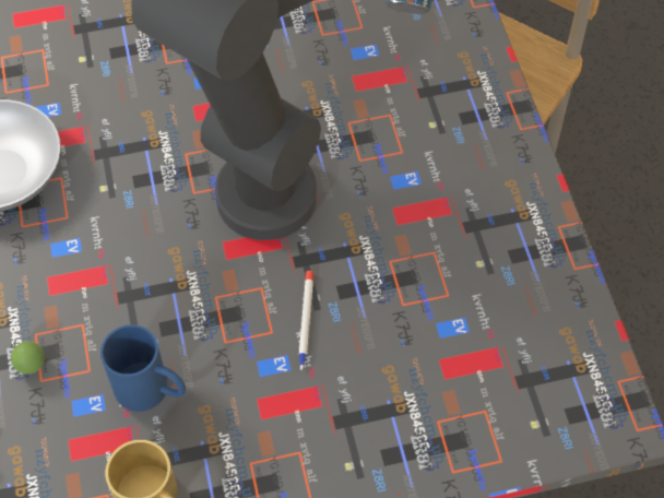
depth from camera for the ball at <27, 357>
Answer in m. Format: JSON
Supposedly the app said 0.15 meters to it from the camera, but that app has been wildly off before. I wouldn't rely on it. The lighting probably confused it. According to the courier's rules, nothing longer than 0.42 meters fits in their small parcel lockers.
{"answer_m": 1.63}

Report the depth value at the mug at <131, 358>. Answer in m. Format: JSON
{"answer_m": 1.65}

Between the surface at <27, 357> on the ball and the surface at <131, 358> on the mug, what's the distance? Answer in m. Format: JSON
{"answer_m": 0.13}

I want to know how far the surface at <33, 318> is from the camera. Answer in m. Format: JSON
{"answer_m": 1.7}

